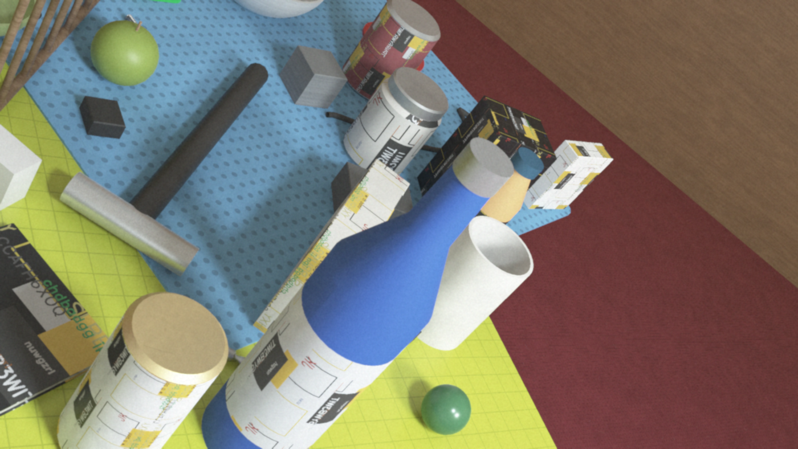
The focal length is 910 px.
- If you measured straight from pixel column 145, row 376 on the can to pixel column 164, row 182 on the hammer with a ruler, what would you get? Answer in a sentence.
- As the crow flies, pixel column 145, row 376 on the can to pixel column 164, row 182 on the hammer is 27.7 cm.
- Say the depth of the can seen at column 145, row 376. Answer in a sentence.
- Measured from the camera, the can seen at column 145, row 376 is 51.2 cm away.
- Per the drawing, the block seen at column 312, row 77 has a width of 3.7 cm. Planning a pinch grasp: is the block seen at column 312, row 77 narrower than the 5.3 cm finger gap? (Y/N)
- Y
